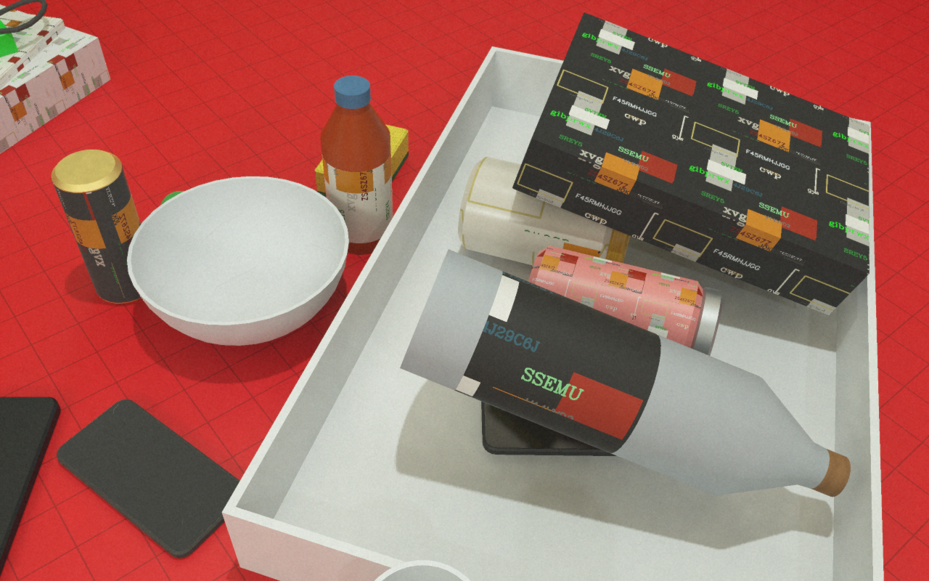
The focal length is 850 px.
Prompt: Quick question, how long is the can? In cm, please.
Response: 14 cm

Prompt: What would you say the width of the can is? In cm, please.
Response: 5 cm

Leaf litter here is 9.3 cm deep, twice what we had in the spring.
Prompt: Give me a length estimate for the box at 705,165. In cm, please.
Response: 28 cm

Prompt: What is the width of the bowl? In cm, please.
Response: 18 cm

